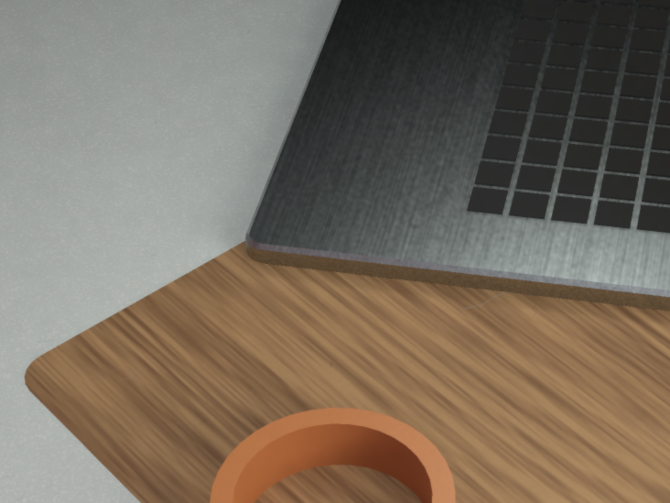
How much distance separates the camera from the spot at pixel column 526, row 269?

850mm

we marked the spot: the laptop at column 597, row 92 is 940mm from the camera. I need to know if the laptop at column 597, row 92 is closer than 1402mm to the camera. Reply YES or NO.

YES

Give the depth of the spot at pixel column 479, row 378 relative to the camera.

819mm

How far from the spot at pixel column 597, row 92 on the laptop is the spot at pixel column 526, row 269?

130mm

